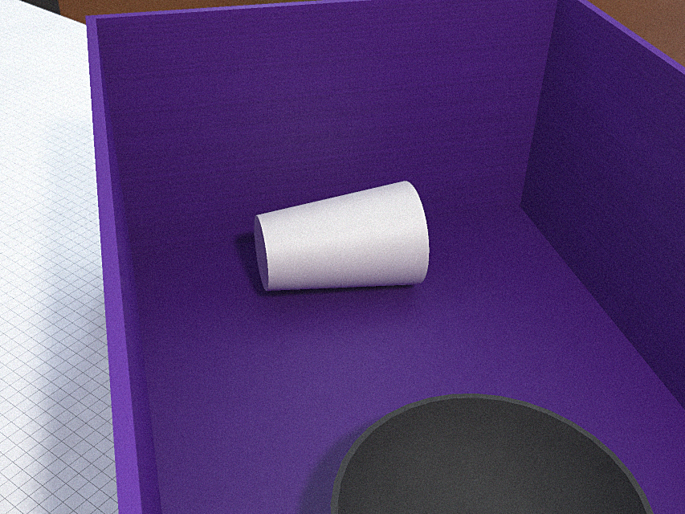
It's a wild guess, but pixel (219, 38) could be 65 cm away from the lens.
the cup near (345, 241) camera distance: 49.9 cm
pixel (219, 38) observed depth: 49.1 cm
